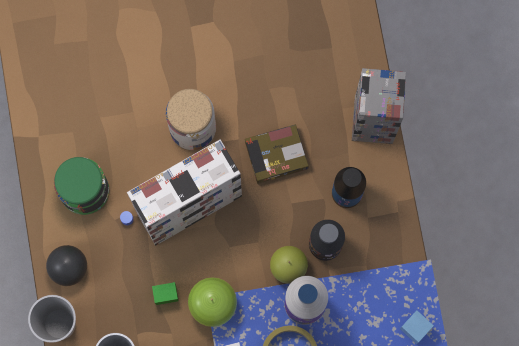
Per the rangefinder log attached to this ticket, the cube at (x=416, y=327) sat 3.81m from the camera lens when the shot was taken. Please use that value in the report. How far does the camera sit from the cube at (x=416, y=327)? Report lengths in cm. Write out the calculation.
Depth ~ 381.0 cm (your figure)
So the depth is 381.0 cm.
